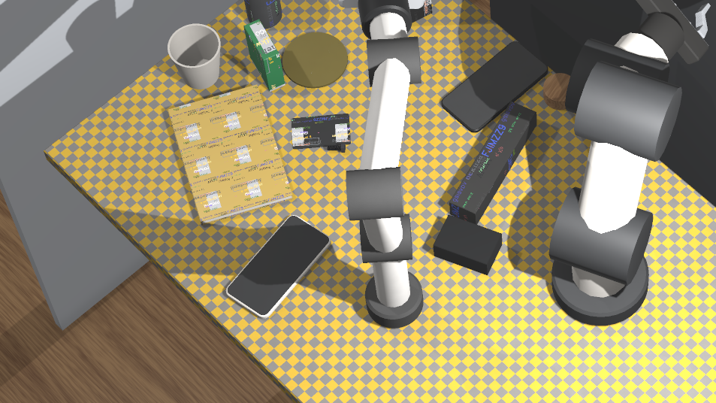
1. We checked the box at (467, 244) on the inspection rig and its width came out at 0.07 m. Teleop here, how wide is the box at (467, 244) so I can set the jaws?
The stated value is 0.07 m.
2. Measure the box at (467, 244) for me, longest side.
0.1 m end to end.
